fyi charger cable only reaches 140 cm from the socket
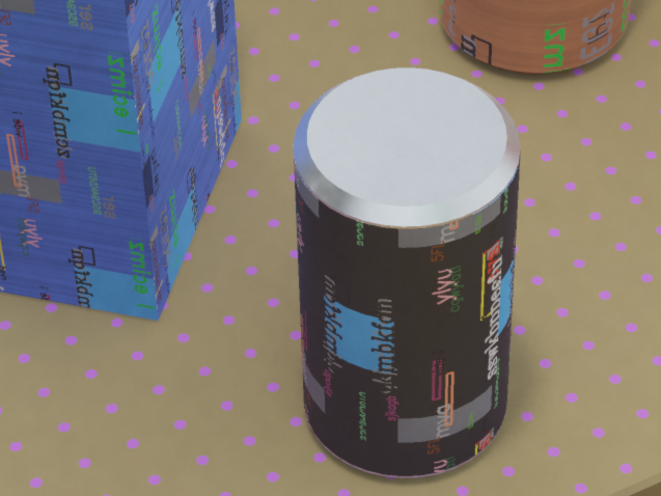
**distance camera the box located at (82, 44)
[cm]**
73.9 centimeters.

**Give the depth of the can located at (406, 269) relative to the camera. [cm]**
70.1 centimeters.

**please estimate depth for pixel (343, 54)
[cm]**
91.5 centimeters.

